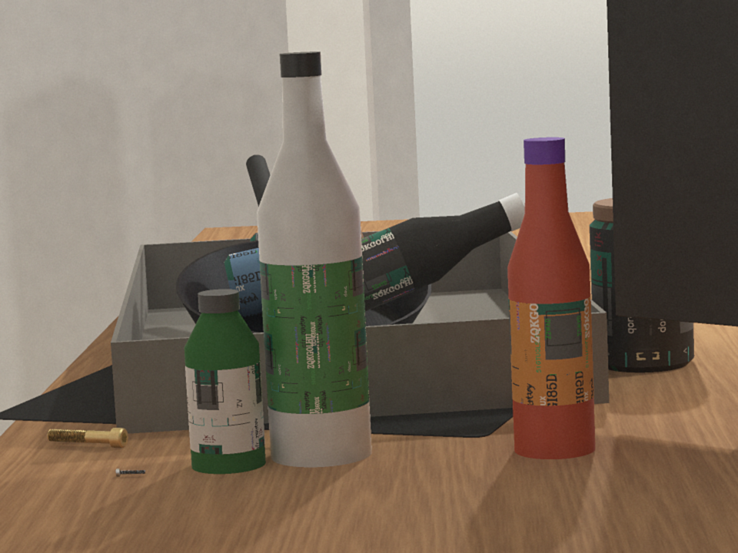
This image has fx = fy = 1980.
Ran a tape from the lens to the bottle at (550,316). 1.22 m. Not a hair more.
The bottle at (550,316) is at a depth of 1.22 m.
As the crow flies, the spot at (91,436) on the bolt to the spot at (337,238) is 0.23 m.
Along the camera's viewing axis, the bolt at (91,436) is 1.32 m out.
